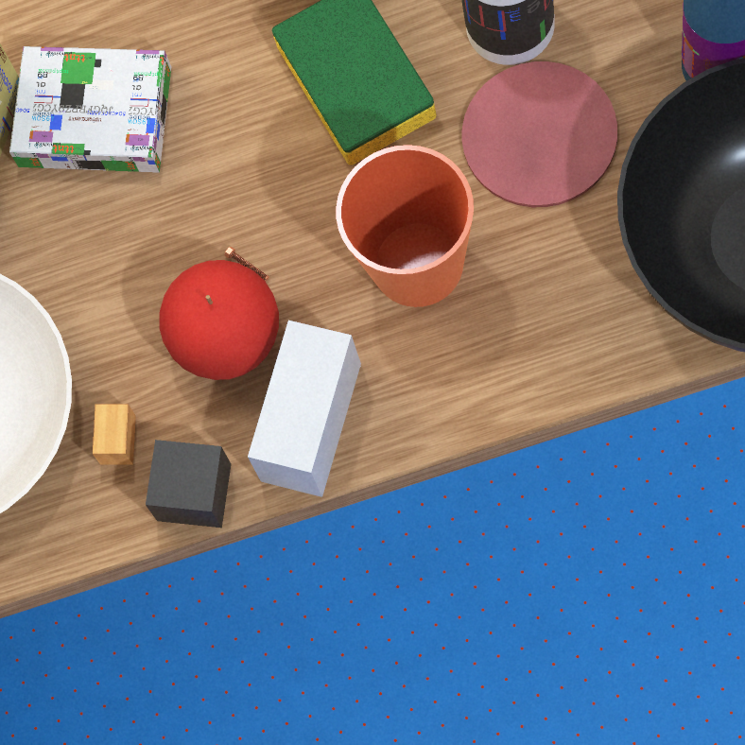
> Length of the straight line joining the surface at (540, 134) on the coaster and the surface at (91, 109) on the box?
As the crow flies, the surface at (540, 134) on the coaster to the surface at (91, 109) on the box is 0.28 metres.
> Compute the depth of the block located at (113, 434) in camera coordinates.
In camera coordinates, the block located at (113, 434) has a depth of 1.6 metres.
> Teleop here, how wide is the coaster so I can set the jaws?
The width across the coaster works out to 0.09 metres.
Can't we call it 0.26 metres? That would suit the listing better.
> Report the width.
Measured across, the coaster comes to 0.09 metres.
